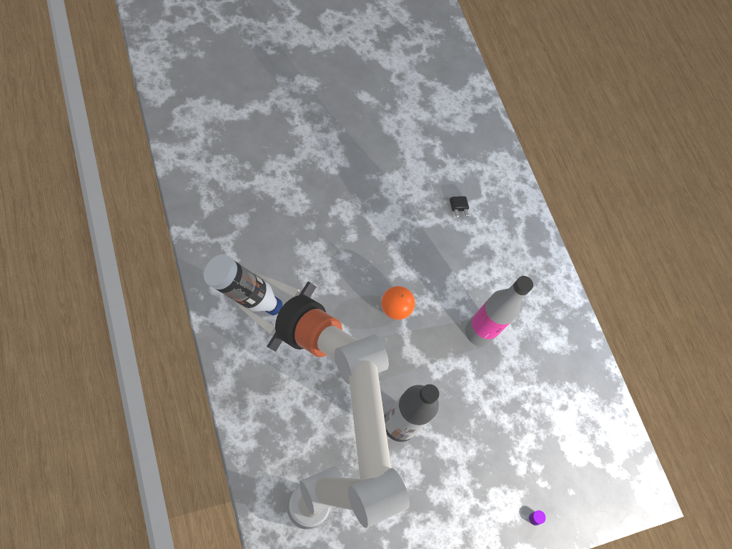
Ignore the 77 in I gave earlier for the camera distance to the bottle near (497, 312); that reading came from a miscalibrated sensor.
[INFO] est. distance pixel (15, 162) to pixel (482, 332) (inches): 66.7
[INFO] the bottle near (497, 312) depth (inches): 56.5
